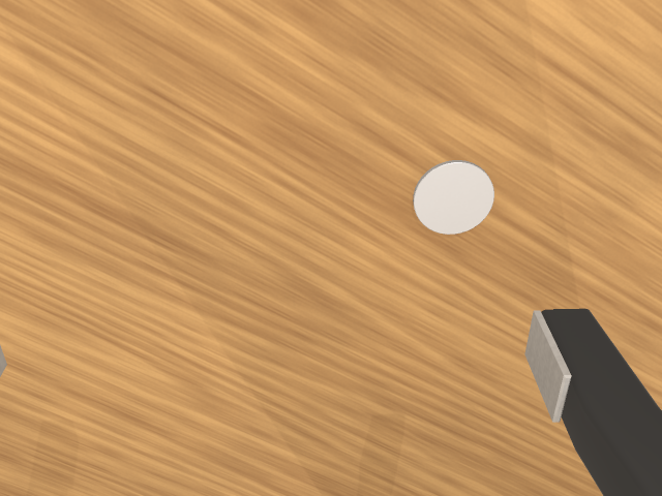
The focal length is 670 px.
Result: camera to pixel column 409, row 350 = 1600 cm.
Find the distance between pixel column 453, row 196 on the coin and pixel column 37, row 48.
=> 12.2 cm.
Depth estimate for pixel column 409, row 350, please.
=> I think there's been a mix-up: it looks like 23 cm, not 1600 cm.
